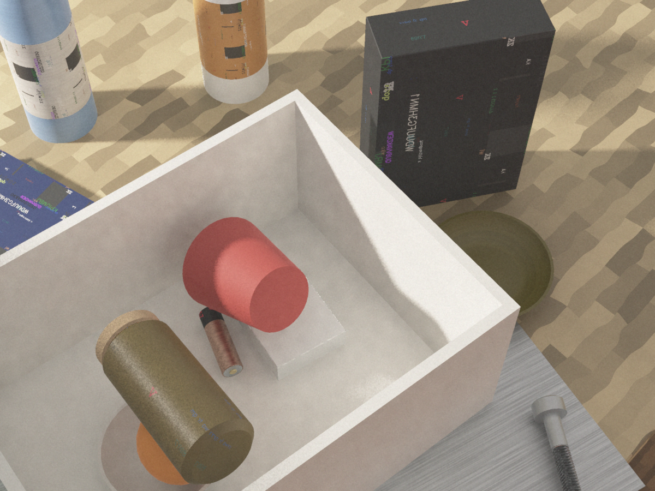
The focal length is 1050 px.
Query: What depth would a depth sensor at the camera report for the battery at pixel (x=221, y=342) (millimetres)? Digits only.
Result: 988
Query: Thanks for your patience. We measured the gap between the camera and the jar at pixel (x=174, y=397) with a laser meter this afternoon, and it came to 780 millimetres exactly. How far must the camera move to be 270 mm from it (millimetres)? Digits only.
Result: 510
